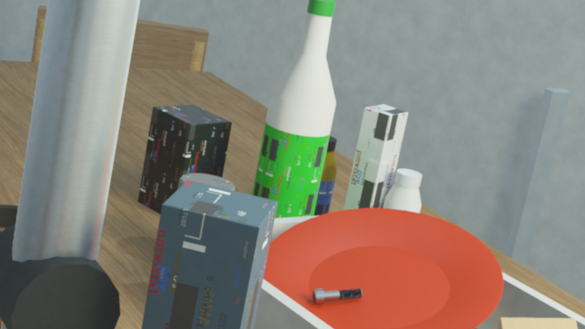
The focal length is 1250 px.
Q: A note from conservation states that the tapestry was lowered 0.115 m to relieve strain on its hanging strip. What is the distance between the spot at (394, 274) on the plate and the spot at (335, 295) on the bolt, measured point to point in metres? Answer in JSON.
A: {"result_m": 0.079}
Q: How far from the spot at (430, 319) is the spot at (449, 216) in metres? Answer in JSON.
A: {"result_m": 3.059}
